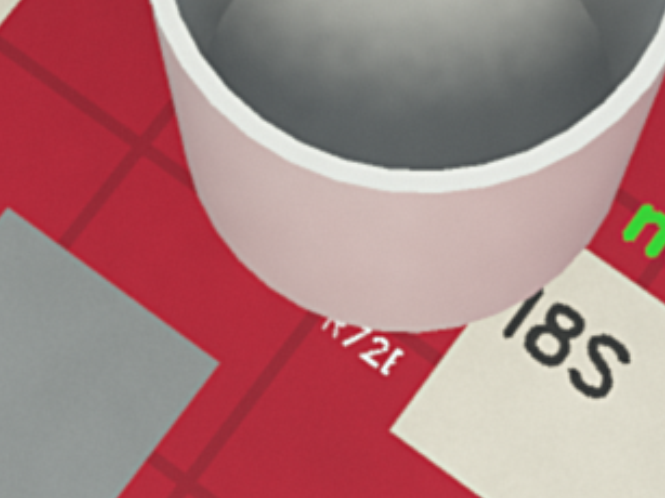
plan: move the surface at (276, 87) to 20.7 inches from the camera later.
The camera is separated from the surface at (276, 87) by 17.4 inches.
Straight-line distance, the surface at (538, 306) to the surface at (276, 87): 2.3 inches.
